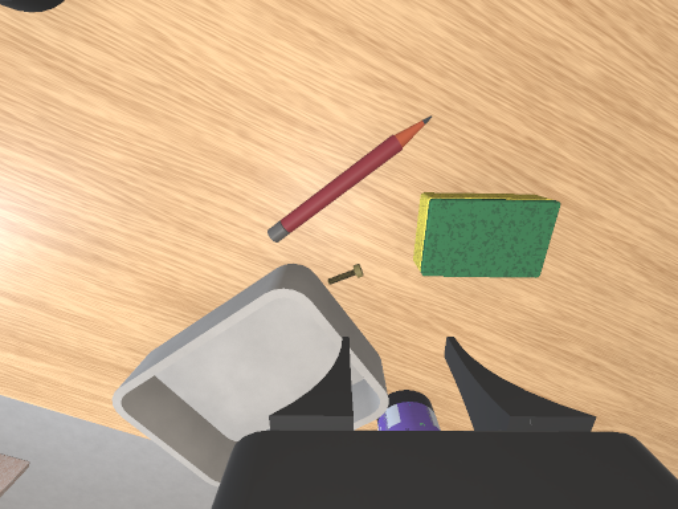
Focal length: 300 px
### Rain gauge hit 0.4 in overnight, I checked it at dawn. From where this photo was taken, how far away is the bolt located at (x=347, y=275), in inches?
9.7

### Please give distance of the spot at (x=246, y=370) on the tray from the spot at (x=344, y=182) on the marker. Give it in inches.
8.1

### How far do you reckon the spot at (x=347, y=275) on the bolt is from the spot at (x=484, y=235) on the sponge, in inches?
4.2

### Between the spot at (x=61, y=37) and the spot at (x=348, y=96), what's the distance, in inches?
7.6

